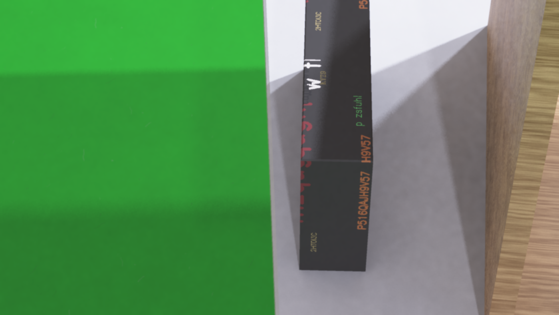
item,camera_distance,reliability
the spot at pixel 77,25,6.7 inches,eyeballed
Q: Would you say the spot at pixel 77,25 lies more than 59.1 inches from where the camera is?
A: Yes.
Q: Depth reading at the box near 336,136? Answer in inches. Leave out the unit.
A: 28.4
